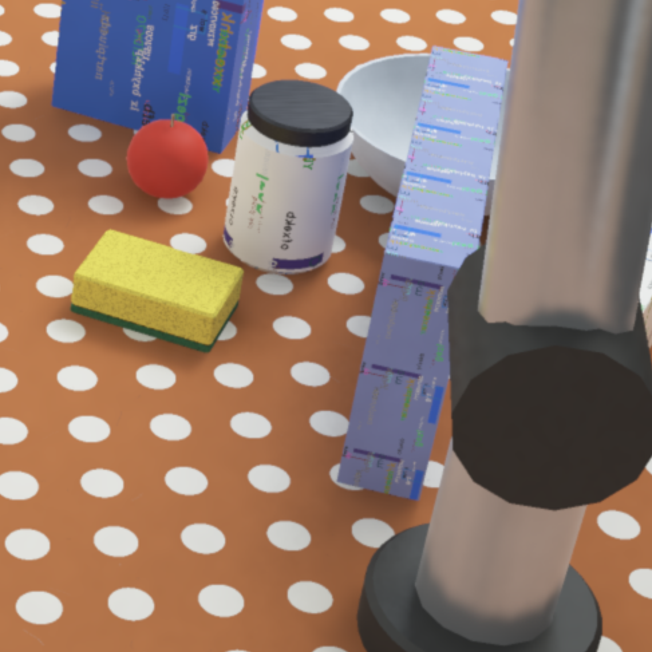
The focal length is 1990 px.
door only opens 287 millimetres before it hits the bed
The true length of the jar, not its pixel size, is 137 millimetres.
